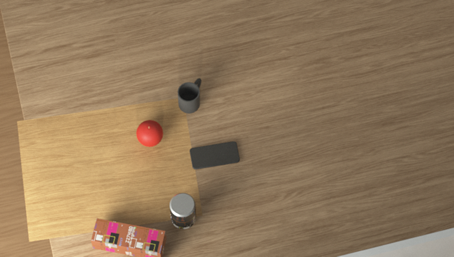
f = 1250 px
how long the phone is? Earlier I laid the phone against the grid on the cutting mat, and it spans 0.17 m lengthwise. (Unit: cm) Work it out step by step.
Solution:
Real size = 17.0 cm (given)
No estimate is needed, so the answer is 17.0 cm.
